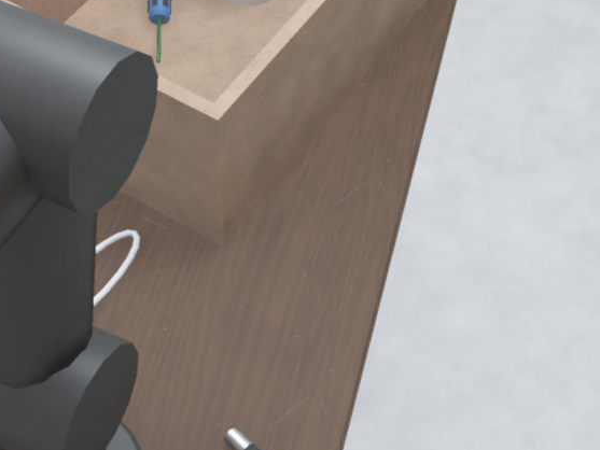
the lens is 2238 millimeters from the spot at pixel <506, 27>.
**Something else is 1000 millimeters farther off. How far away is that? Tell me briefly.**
That would be 3238 millimeters.

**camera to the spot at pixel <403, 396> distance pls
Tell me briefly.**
1821 millimeters from the camera.

